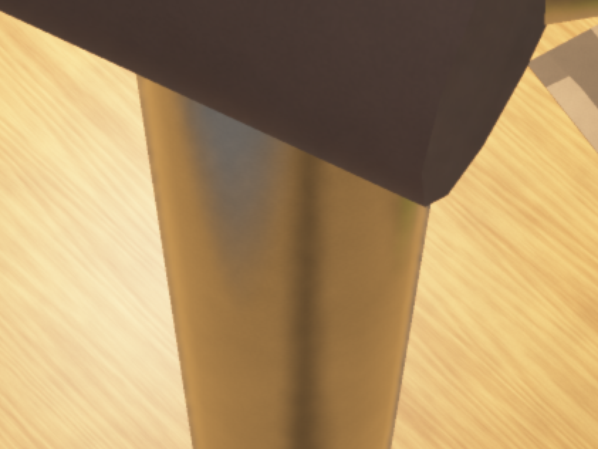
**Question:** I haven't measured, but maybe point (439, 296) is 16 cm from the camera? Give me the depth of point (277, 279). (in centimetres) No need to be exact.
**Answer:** 34 cm

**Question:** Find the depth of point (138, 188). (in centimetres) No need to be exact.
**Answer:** 82 cm

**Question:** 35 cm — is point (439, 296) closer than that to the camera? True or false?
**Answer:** false

